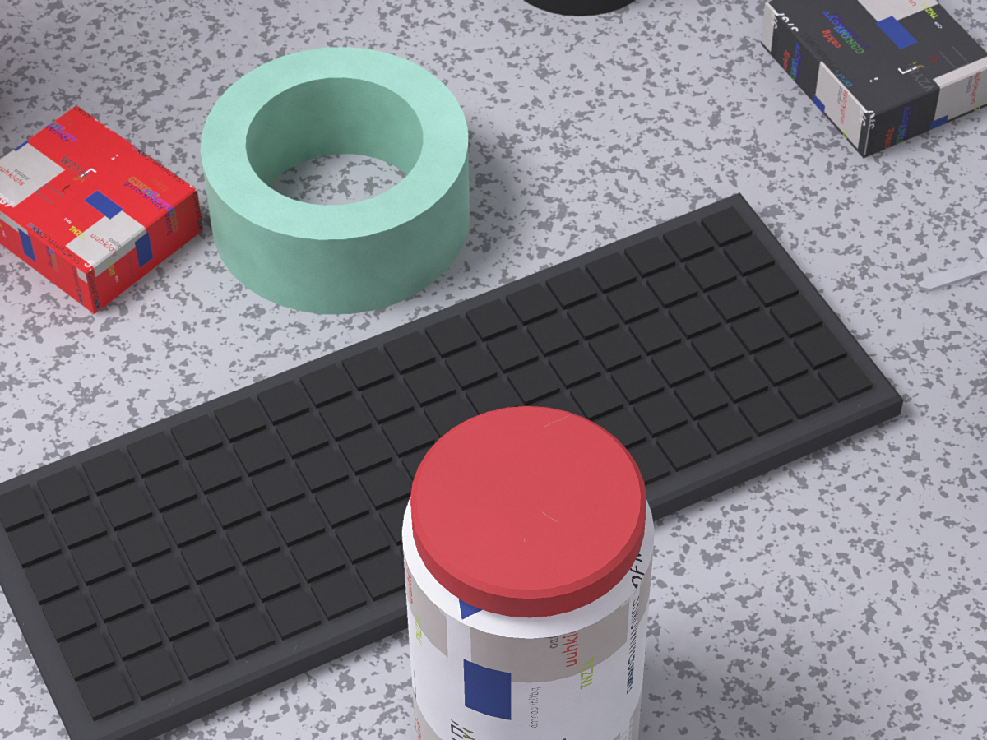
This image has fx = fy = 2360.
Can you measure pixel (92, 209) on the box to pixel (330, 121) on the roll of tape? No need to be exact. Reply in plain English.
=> About 12 centimetres, straight-line.
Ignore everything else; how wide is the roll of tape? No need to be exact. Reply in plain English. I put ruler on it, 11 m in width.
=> About 11 centimetres, going by the photo. Is 11 m a typo?
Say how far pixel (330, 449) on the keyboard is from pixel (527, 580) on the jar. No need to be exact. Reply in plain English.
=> It comes to 22 centimetres.
